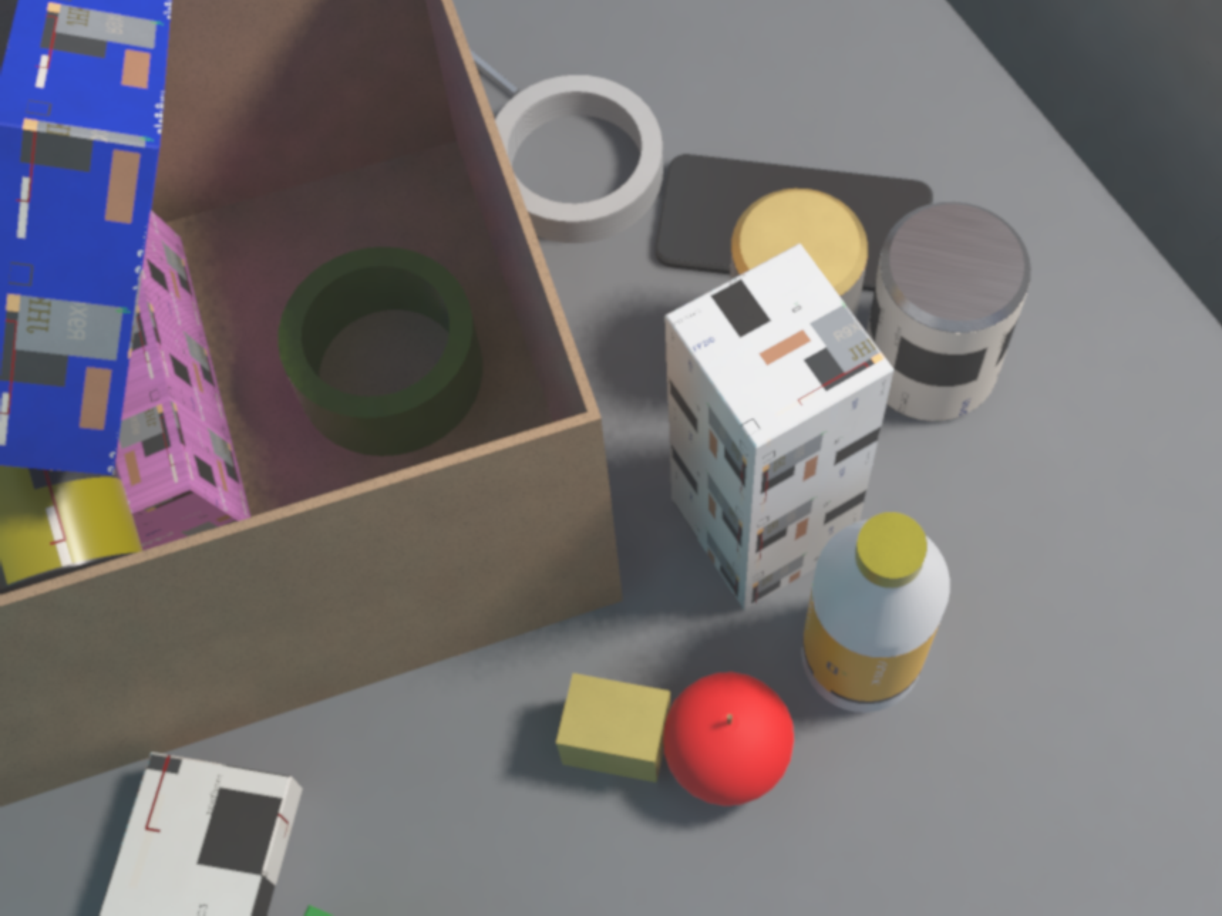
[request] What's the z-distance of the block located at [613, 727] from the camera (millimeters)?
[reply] 812 millimeters or so.
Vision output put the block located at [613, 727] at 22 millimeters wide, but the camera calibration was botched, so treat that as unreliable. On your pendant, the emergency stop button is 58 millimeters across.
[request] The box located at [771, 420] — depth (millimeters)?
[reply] I'd say 705 millimeters.
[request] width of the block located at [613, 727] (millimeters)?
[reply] That'd be about 47 millimeters.
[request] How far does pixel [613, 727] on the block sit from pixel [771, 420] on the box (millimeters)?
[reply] They're about 195 millimeters apart.
